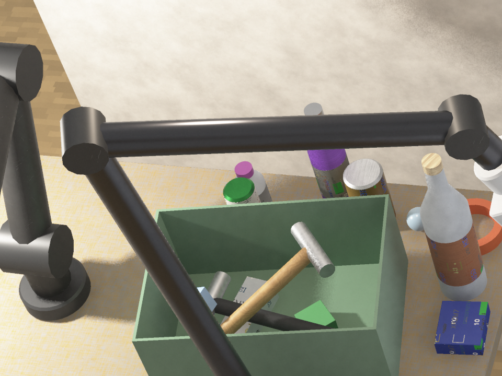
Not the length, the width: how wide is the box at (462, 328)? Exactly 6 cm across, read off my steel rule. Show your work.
Real size = 6.0 cm, as given
There's nothing to calculate: the width is 6.0 cm.
